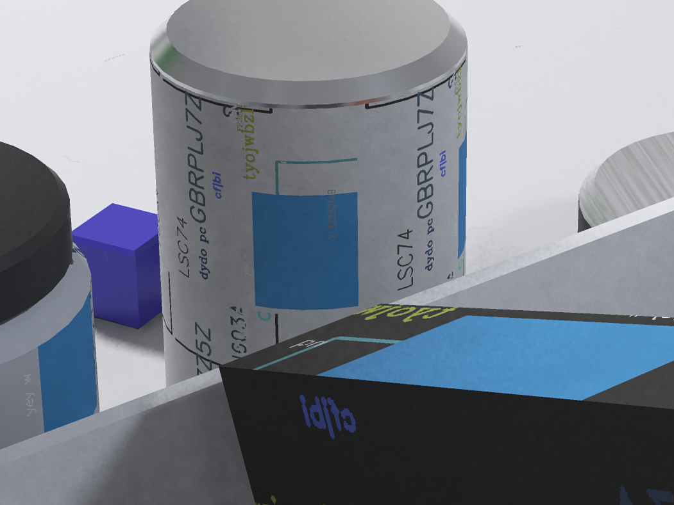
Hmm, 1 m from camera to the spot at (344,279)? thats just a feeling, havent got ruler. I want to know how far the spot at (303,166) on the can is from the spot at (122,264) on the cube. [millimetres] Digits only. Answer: 127
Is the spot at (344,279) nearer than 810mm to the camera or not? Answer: Yep.
